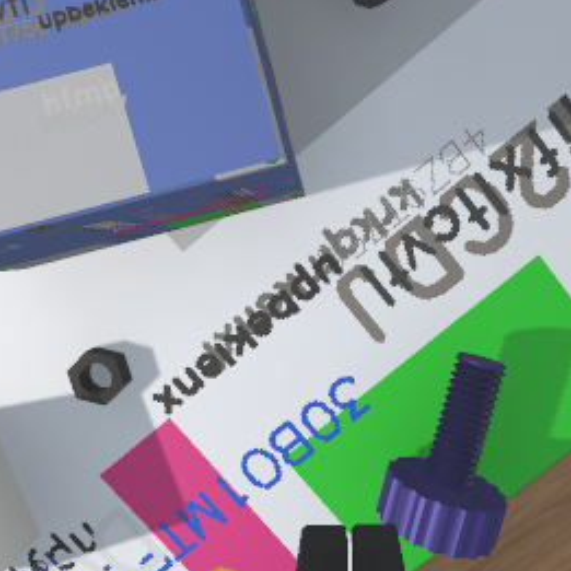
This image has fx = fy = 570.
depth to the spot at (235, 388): 19.5 cm
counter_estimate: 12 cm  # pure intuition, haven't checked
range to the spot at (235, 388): 19.5 cm
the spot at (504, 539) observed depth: 113.4 cm
